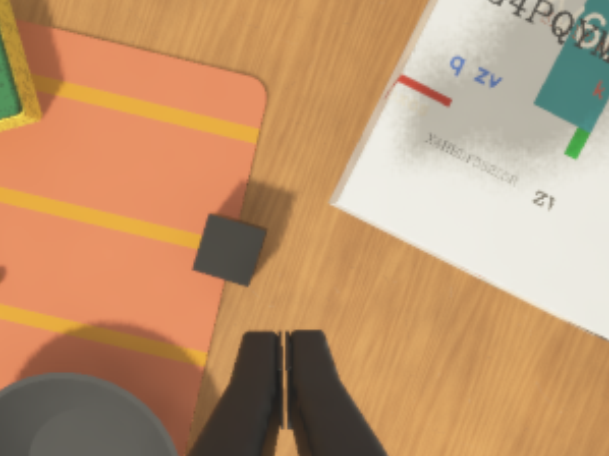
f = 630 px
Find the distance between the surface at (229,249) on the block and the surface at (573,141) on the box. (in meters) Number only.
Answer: 0.154
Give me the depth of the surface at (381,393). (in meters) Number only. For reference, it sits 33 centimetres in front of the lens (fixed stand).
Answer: 0.33
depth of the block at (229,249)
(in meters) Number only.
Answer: 0.295
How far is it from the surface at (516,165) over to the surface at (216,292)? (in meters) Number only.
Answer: 0.158
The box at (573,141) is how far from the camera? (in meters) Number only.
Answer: 0.255
